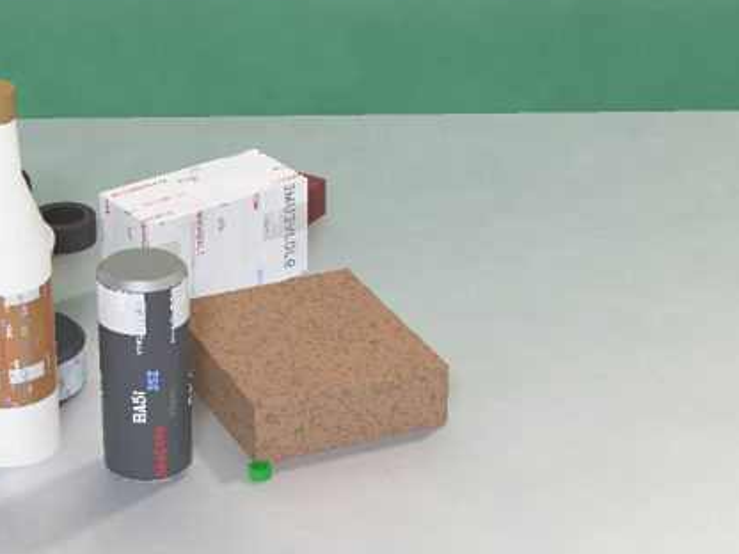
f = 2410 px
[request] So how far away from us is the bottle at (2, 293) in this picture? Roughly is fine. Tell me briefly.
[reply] I'd say 1.4 m.
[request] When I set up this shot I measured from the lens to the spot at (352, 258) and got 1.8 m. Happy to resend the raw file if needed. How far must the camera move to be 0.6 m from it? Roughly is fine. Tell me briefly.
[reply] It works out to 1.2 m.
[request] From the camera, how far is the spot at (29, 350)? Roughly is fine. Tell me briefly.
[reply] 1.5 m.
